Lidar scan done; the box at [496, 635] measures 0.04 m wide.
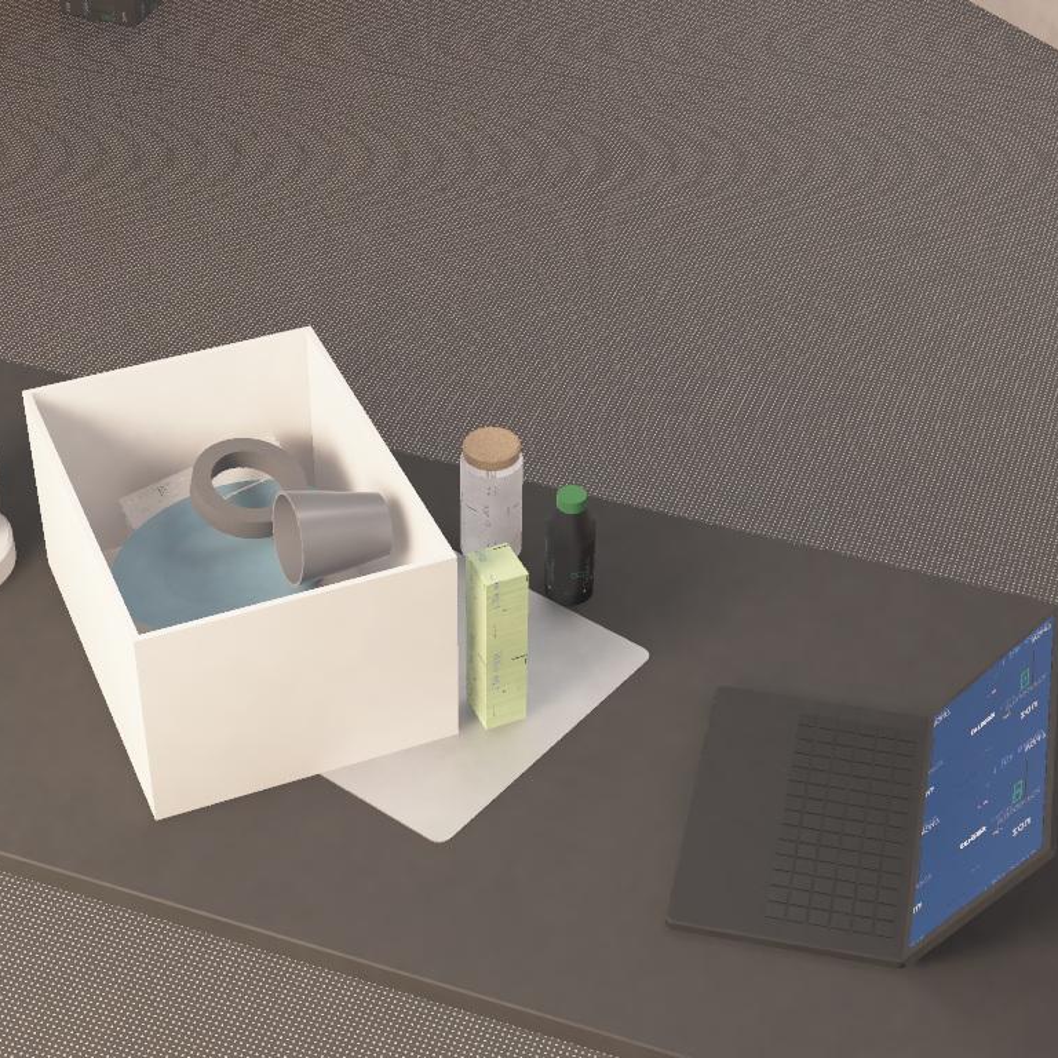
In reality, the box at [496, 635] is 0.04 m wide.
